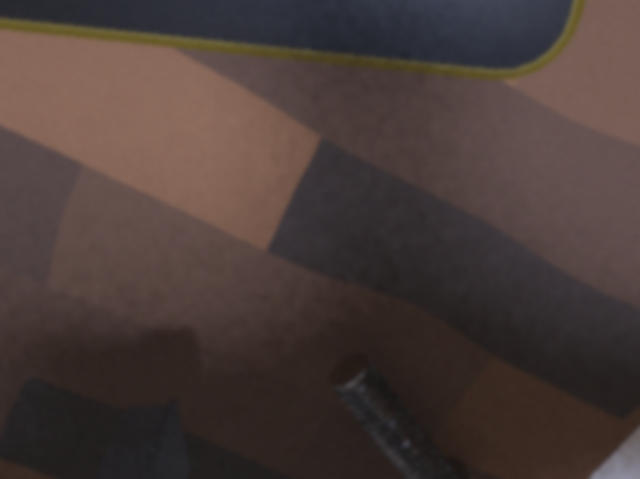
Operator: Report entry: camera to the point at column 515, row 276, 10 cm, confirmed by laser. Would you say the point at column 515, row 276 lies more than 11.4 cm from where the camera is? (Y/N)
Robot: N
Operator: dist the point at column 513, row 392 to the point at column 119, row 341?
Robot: I get 5.5 cm.
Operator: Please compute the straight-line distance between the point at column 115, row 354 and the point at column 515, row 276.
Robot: Straight line: 5.5 cm.
